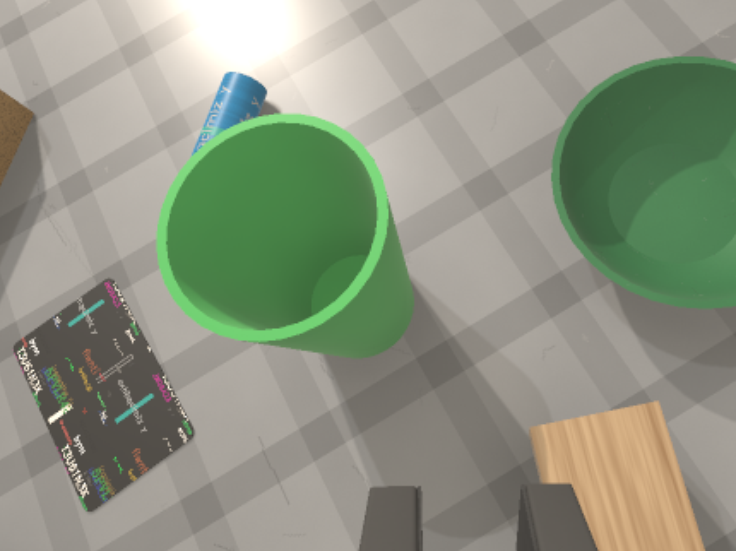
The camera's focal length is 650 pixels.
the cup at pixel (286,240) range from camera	25 centimetres
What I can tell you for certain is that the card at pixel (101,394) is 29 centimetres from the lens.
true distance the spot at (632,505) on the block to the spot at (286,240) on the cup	15 centimetres
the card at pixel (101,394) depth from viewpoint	29 centimetres
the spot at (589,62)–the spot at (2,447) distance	31 centimetres
